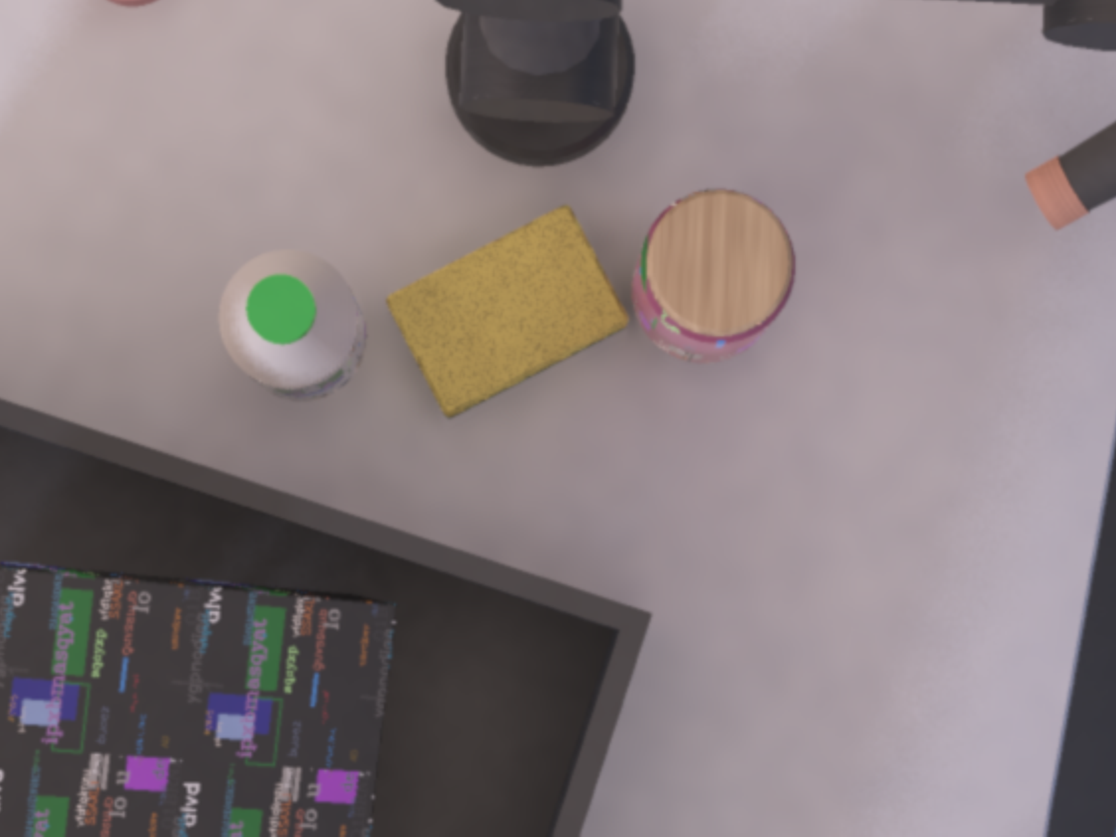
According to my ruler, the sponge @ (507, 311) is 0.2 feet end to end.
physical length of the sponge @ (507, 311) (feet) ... 0.2
